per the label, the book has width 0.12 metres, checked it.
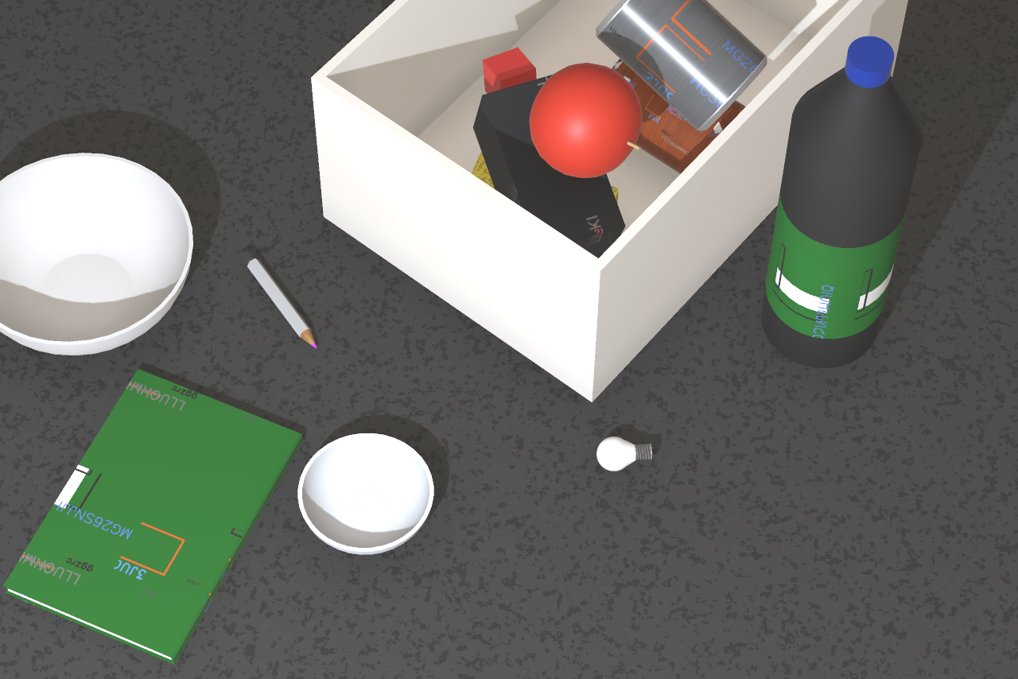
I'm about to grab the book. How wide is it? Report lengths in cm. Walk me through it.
Physical size ~ 12.0 cm (as stated)
There's nothing to calculate: the width is 12.0 cm.
